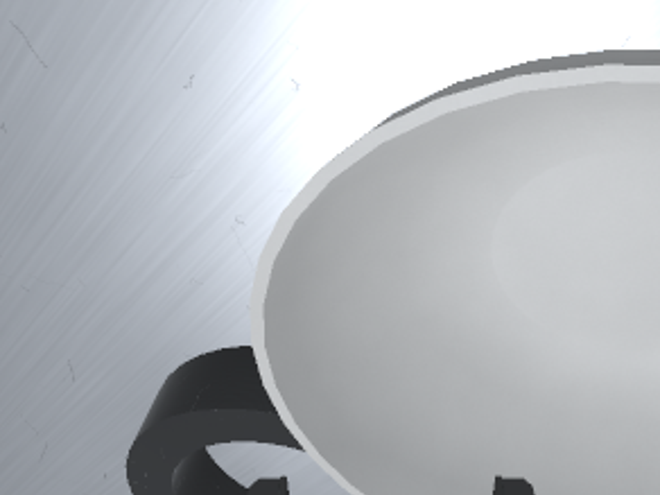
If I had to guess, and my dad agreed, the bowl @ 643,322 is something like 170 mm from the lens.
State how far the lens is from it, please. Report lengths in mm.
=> The camera is 227 mm from the bowl @ 643,322.
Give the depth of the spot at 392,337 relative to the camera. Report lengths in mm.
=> I'd estimate 234 mm.
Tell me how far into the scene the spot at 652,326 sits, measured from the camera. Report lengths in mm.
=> Its depth is about 227 mm.
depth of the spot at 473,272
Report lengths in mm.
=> The depth is 229 mm.
